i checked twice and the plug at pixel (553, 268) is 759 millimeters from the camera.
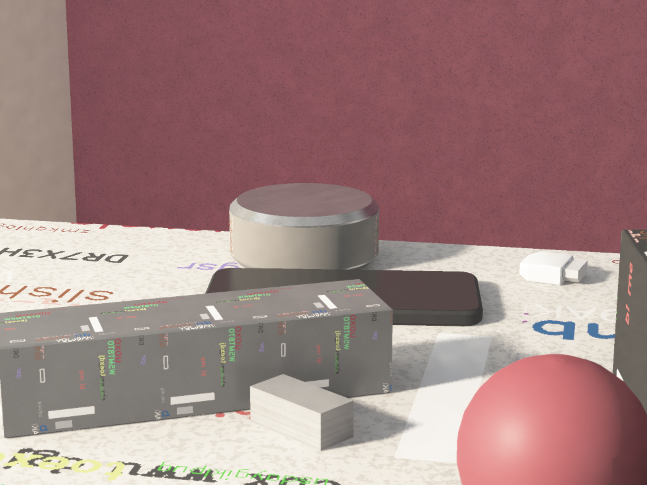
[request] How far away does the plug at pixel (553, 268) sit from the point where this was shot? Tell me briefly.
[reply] 759 millimeters, going by the figure you gave.
